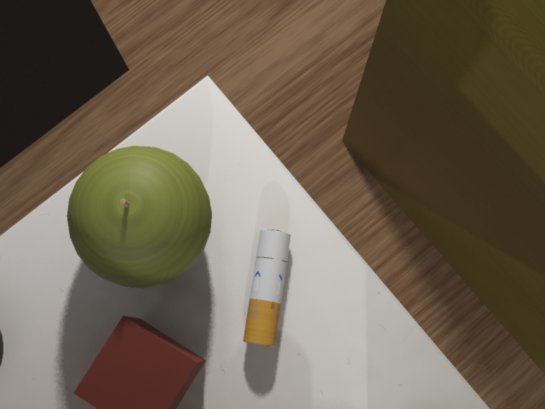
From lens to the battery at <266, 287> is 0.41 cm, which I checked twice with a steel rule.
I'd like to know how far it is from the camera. It looks closer to 0.41 m, so I'd double-check that 0.41 cm.
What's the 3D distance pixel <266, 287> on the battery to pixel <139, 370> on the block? 0.084 m
